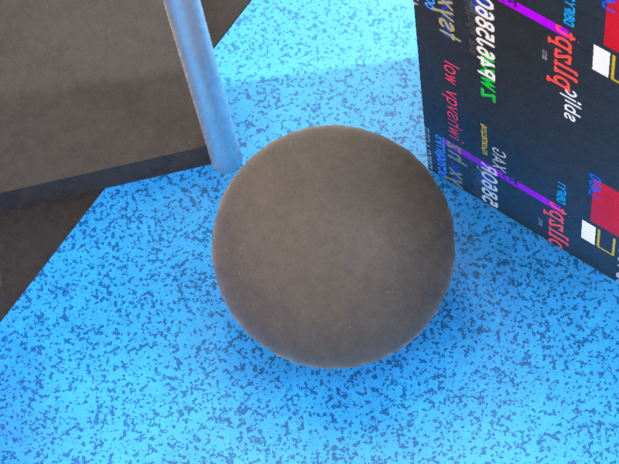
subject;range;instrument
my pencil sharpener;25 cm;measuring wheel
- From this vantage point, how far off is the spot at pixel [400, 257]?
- Approx. 46.6 cm.
